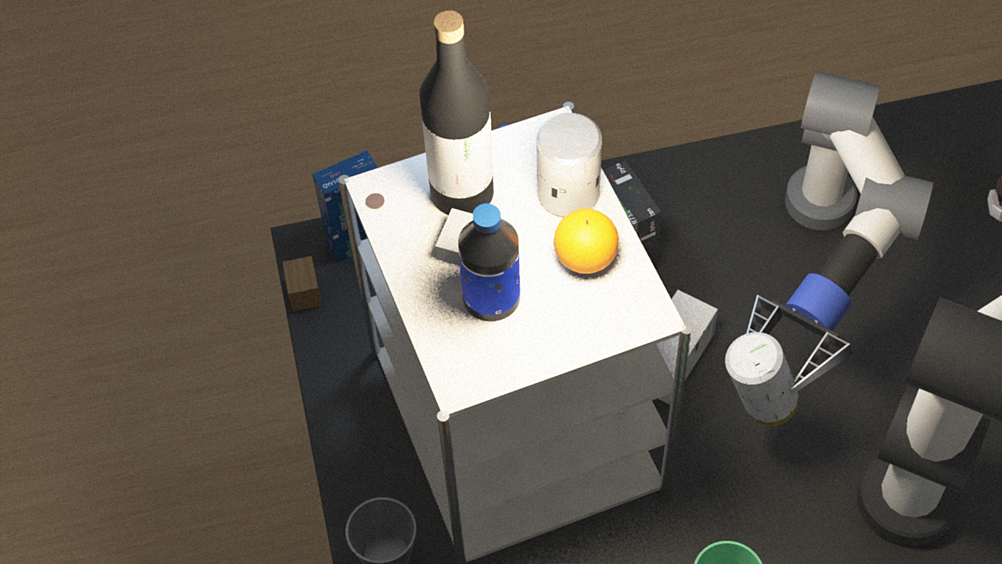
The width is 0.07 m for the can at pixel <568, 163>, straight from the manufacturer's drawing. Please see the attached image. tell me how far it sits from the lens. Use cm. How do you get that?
Real span = 7.0 cm, as given
Edges: (537, 164), (600, 164)
Span in pixels = 600 - 537 = 63 px
Focal length ≈ 1610 px
Depth = focal length · real span / span in pixels = 1610 · 7.0 / 63 = 178.9 cm
